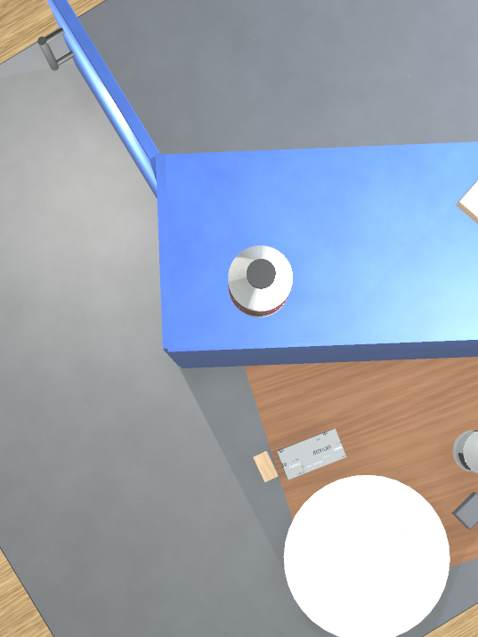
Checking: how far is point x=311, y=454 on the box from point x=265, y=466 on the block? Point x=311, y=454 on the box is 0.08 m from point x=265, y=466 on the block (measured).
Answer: 0.08 m
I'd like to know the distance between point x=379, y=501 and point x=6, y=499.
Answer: 0.61 m
